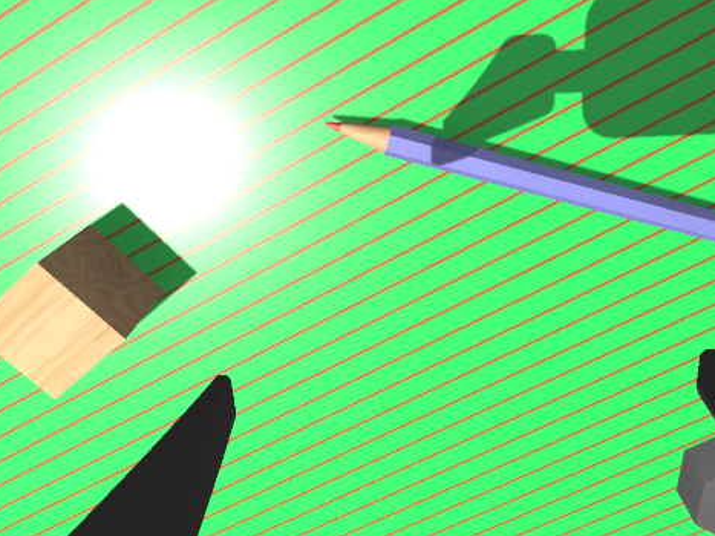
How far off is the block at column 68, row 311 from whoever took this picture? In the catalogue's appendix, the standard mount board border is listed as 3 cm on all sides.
around 18 cm
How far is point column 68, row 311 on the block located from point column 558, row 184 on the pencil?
around 14 cm
